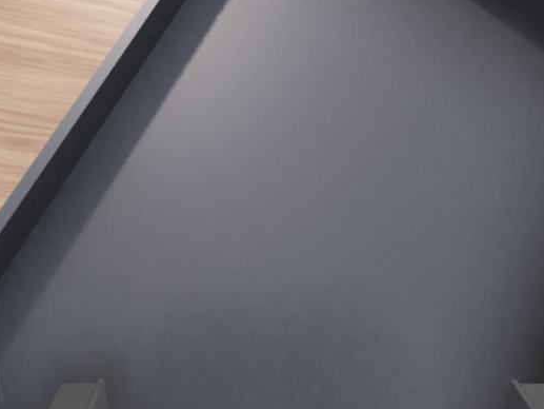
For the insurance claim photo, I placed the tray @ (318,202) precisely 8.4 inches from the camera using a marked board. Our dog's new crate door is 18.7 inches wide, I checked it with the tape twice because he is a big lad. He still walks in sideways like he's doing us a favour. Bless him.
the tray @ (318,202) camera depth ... 8.4 inches.
